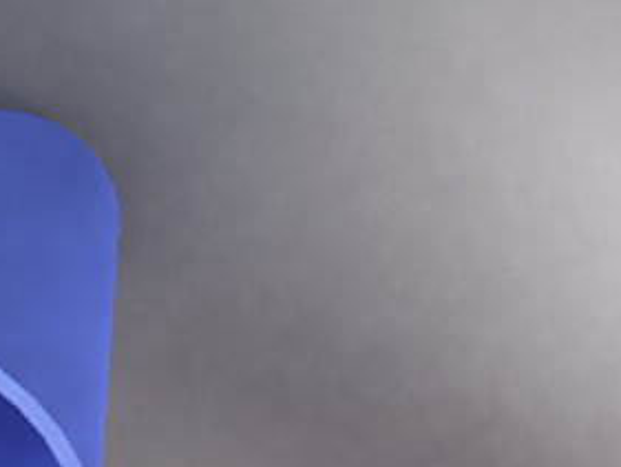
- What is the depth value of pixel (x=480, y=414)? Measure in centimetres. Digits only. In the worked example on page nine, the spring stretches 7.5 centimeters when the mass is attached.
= 27.4
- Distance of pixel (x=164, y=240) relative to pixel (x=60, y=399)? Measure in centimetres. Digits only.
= 11
